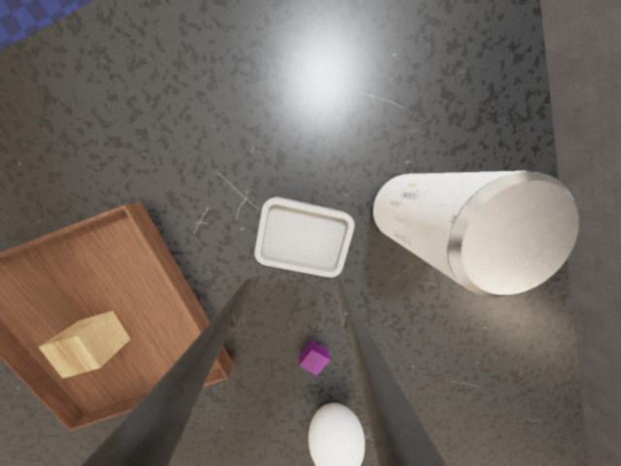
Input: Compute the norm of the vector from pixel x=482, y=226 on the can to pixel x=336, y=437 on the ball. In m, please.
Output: Roughly 0.269m.
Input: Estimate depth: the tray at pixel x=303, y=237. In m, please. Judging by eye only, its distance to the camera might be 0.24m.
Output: Roughly 0.222m.
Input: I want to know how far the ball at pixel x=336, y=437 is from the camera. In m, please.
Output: Roughly 0.233m.
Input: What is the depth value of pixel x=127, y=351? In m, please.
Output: Roughly 0.247m.
